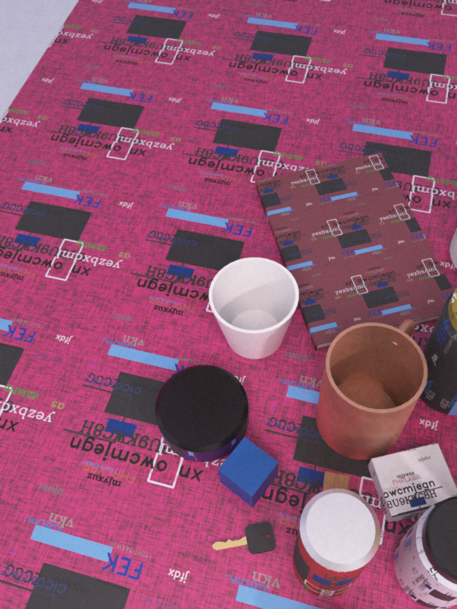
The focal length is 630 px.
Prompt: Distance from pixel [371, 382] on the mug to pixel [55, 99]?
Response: 0.564 metres.

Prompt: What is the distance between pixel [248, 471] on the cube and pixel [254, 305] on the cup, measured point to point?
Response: 0.183 metres.

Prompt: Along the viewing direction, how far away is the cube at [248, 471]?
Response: 0.536 metres.

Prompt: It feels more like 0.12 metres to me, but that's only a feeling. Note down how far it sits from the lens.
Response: 0.536 metres.

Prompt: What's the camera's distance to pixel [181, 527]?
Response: 0.55 metres.

